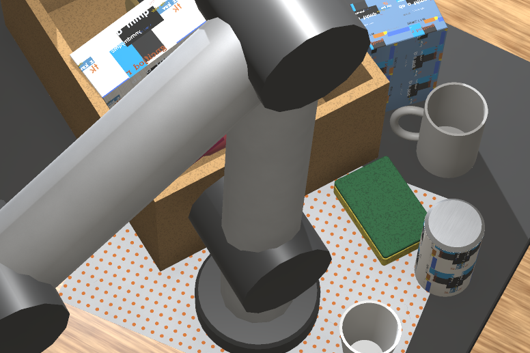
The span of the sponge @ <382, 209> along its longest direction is 0.12 m.
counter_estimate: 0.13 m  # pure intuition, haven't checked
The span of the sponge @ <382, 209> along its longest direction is 0.12 m.
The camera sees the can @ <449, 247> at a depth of 1.82 m.
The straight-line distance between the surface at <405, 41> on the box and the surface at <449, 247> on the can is 0.25 m.
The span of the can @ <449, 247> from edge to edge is 0.06 m.
